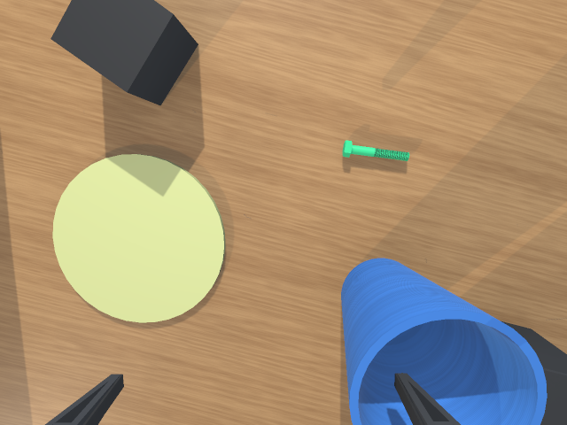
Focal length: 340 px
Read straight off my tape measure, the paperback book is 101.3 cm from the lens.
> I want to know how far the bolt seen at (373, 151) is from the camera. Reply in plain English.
The bolt seen at (373, 151) is at a depth of 18.4 cm.
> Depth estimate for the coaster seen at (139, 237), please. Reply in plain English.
The distance between the lens and the coaster seen at (139, 237) is 19.8 cm.
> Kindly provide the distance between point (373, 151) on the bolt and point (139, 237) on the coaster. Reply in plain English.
As the crow flies, point (373, 151) on the bolt to point (139, 237) on the coaster is 14.2 cm.
